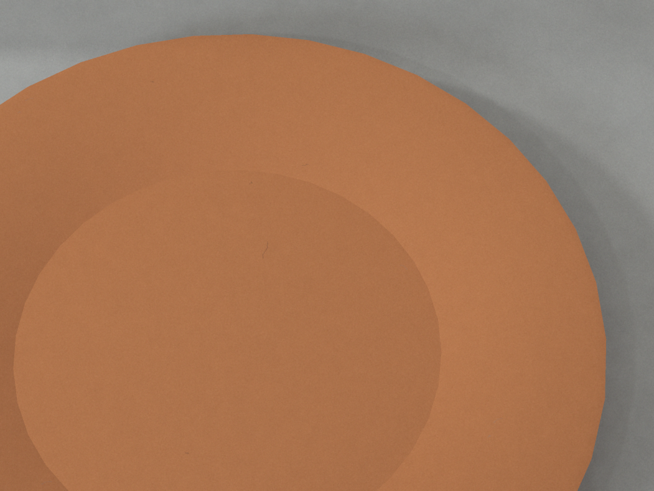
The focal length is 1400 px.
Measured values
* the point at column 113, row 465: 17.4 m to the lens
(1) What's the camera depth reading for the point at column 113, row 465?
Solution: 17.4 m can't be right. It looks like about 17.4 in.
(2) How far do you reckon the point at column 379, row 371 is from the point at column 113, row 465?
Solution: Approx. 3.6 in
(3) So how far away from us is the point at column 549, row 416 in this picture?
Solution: Approx. 17.4 in
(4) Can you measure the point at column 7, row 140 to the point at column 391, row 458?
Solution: Approx. 7 in
